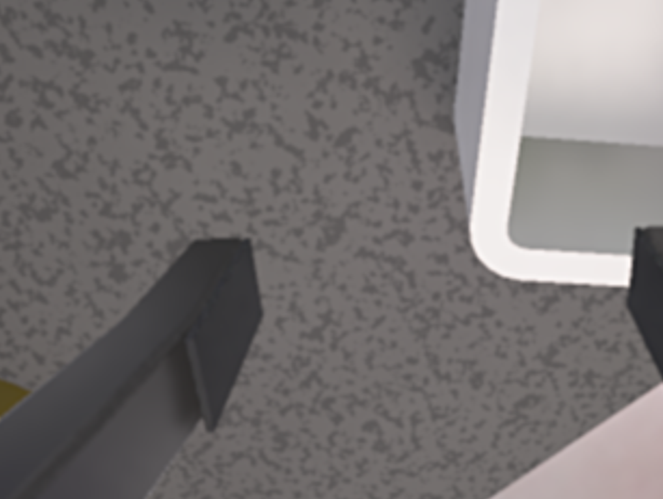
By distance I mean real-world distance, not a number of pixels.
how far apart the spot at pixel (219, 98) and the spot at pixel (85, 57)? Roughly 4.3 cm.
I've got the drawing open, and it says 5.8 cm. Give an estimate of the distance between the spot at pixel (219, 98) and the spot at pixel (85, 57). No need to estimate: it's 5.8 cm.
